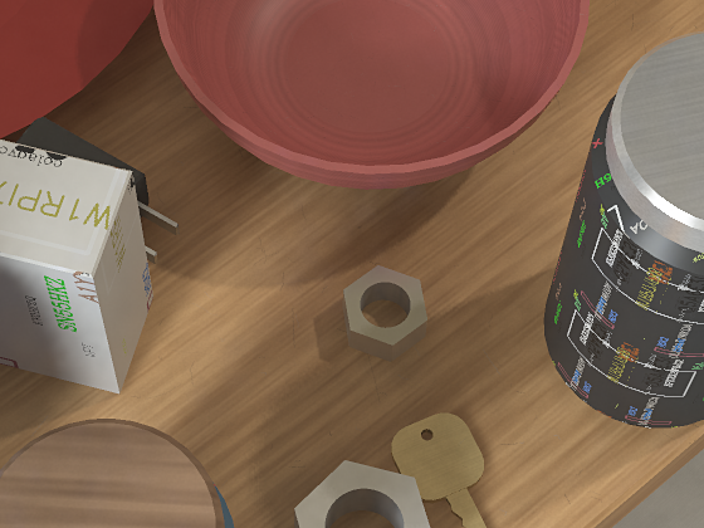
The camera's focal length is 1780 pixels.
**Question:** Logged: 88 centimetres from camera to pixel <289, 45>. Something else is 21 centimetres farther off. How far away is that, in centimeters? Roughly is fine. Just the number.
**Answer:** 109

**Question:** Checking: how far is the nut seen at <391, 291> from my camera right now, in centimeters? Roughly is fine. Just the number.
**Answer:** 81

